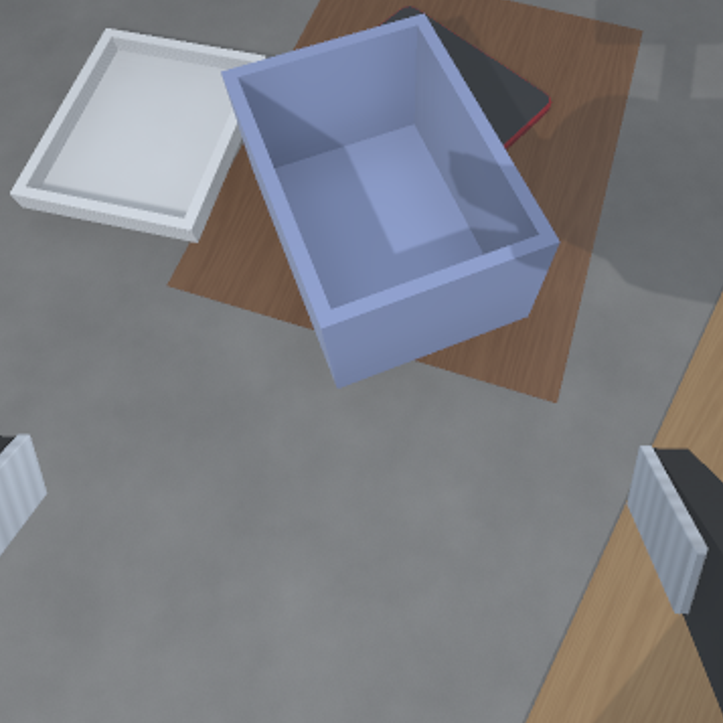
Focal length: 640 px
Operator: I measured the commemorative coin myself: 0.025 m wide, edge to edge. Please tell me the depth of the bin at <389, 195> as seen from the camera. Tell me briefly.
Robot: 0.438 m or so.
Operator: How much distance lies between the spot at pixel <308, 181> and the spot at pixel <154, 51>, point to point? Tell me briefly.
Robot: Around 0.171 m.
